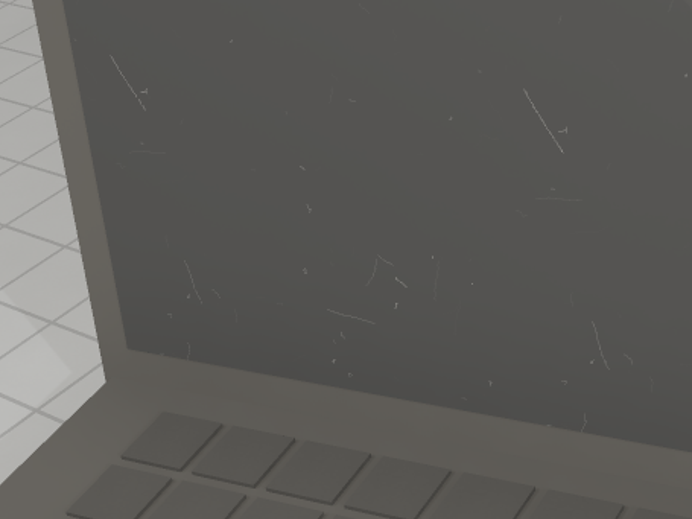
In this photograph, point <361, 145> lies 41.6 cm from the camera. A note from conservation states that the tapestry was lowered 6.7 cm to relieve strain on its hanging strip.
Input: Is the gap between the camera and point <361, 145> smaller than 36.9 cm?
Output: No
